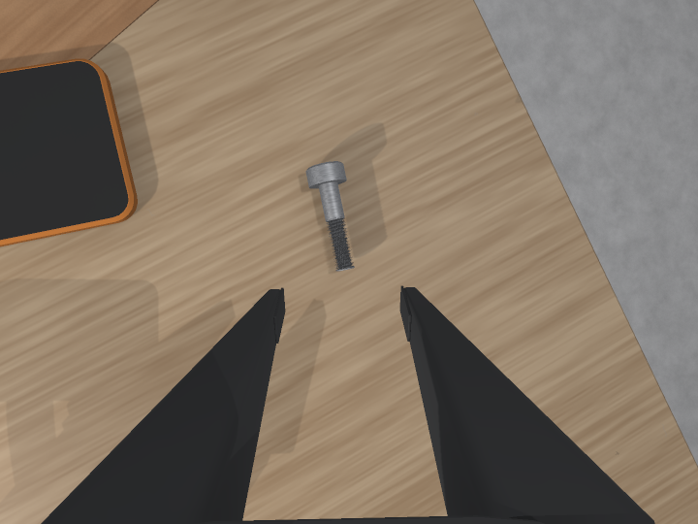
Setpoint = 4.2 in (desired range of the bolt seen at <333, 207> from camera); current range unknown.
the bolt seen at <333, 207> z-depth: 8.4 in.
